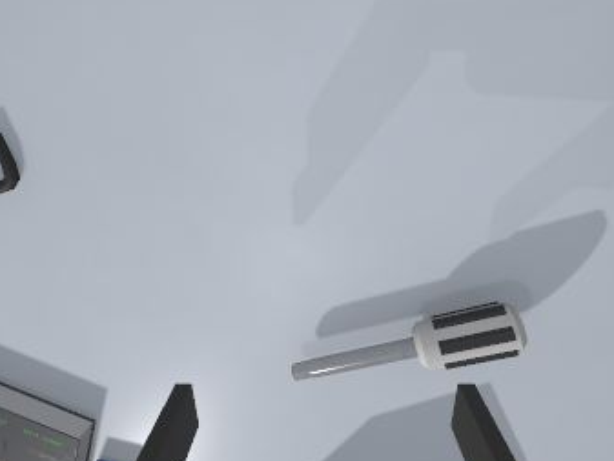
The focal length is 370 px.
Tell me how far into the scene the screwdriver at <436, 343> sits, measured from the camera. 158 mm
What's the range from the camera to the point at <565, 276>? 161 mm
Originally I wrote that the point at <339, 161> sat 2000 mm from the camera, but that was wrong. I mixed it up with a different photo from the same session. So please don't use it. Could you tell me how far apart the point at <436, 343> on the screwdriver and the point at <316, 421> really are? 98 mm
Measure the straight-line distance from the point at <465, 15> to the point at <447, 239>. 86 mm
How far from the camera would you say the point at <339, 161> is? 160 mm
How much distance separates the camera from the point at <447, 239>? 164 mm
